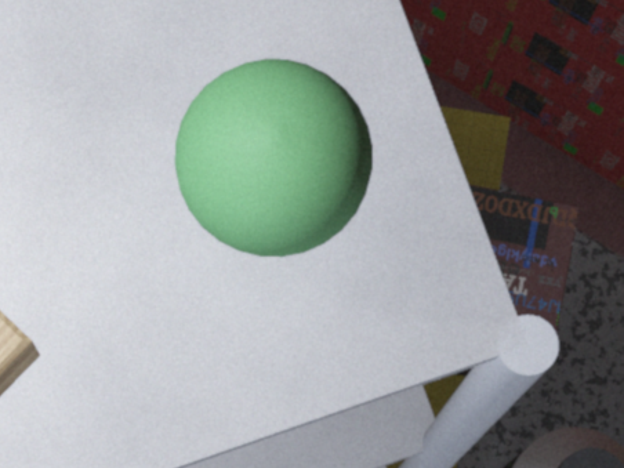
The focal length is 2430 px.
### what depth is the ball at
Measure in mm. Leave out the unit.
503

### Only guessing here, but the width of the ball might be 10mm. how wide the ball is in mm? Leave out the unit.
42

